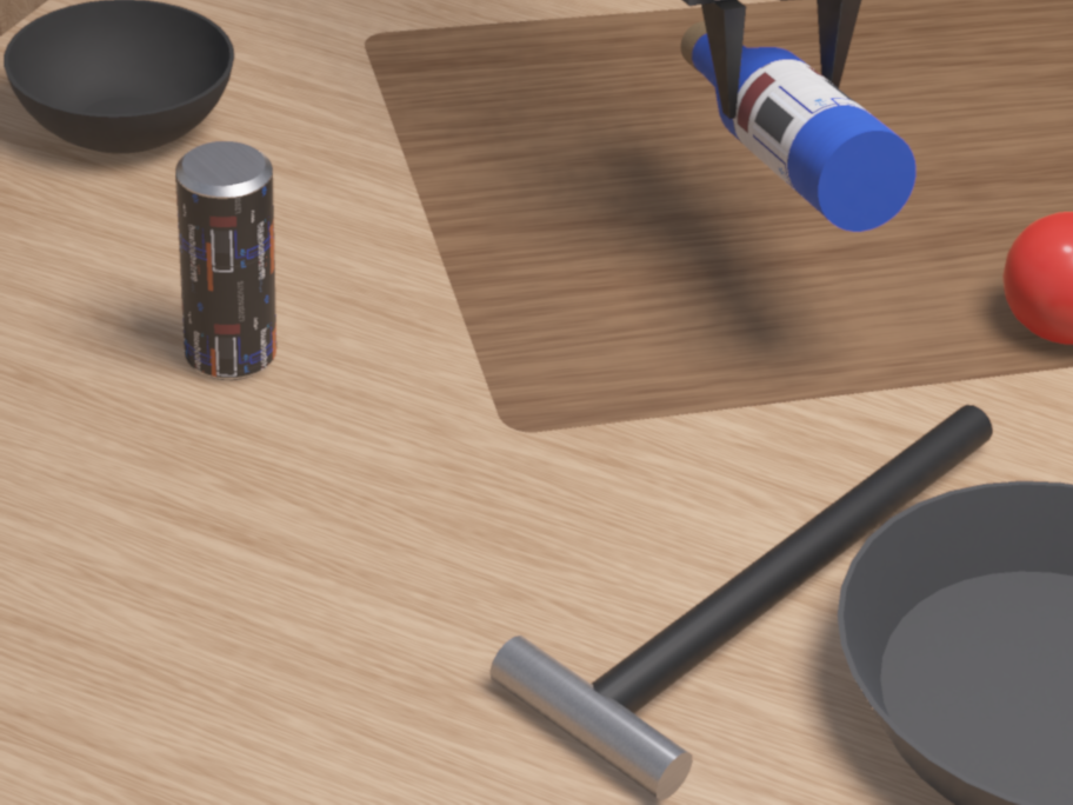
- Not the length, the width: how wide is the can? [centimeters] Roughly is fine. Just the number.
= 5
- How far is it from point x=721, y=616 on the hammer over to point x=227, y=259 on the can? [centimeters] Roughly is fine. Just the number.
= 34
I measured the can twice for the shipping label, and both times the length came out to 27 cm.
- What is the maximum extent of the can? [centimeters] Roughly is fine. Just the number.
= 27
